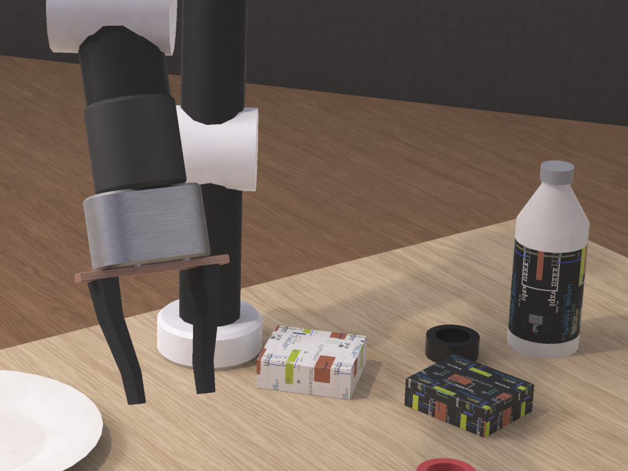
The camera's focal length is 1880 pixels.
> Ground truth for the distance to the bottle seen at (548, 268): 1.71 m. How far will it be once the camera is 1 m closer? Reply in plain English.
That comes to 0.71 m.
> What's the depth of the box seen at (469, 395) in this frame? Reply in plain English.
The camera is 1.61 m from the box seen at (469, 395).
